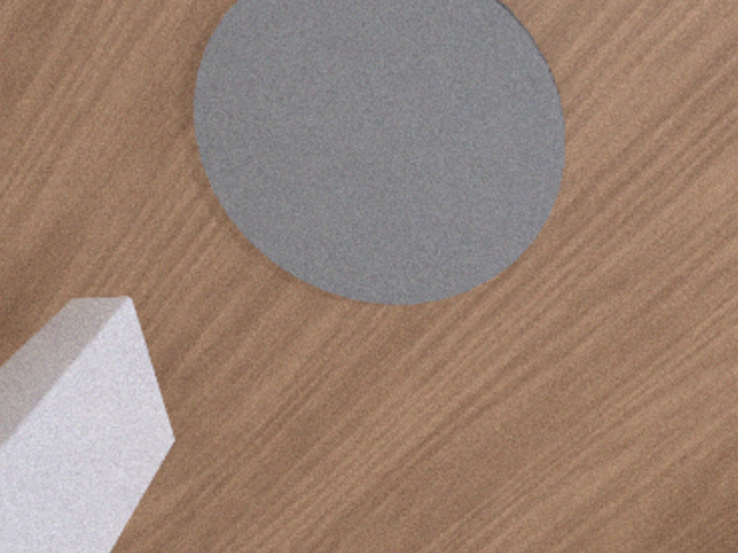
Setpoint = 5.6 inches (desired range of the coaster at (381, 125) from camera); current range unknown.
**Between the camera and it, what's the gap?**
8.6 inches

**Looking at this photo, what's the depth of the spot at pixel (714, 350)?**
9.3 inches

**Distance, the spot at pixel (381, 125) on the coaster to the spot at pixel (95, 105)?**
2.9 inches

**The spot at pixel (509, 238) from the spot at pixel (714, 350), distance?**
2.8 inches

